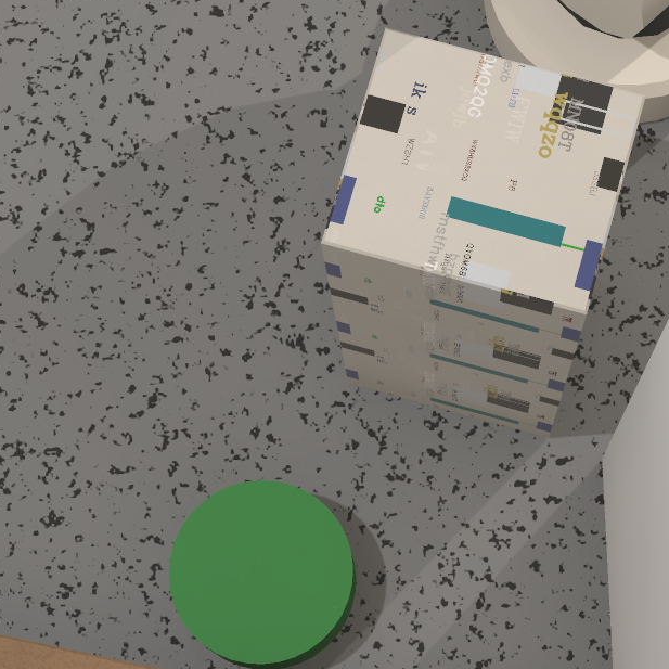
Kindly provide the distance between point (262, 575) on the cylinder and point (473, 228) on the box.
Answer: About 191 millimetres, straight-line.
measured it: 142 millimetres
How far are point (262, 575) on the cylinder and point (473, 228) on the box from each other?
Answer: That's given as 142 millimetres.
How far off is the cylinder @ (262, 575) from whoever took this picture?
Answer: It's 529 millimetres away.
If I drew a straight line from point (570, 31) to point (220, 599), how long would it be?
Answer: It comes to 176 millimetres.
